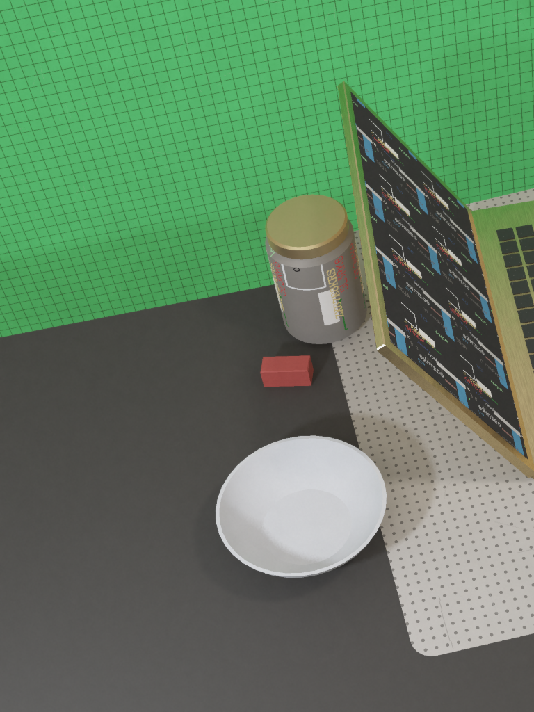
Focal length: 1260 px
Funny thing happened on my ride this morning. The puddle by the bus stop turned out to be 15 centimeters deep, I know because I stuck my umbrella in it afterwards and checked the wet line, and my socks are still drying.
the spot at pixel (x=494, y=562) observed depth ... 100 centimeters
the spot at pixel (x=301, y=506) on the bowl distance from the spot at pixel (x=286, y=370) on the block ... 14 centimeters
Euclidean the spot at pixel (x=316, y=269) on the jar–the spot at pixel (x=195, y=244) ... 59 centimeters
